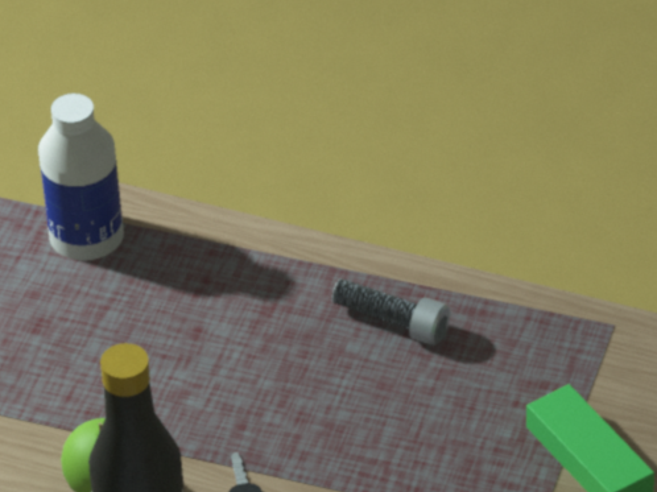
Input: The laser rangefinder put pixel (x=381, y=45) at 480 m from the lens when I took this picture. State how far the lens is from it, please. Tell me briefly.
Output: About 4.14 m, going by the photo. Is 480 m a typo?
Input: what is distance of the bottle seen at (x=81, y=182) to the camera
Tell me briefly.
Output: The bottle seen at (x=81, y=182) sits about 2.49 m away.
